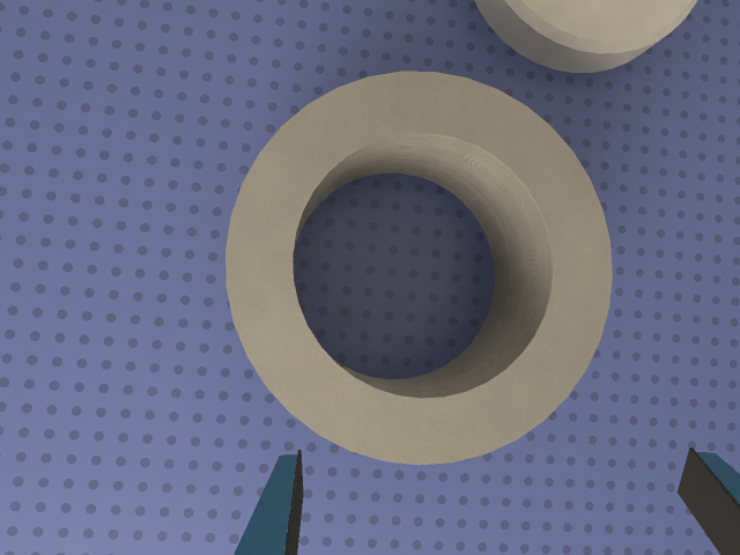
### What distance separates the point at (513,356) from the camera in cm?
17.2

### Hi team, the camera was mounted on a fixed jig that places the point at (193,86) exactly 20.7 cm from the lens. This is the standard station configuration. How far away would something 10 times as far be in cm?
207

